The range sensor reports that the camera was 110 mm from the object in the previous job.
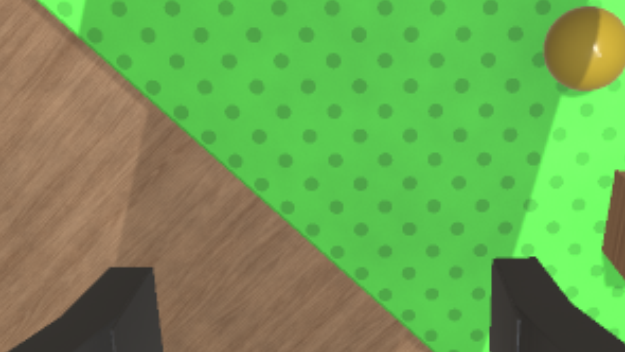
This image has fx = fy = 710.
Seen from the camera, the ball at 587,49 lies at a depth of 305 mm.
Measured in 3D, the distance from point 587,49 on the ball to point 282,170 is 163 mm.
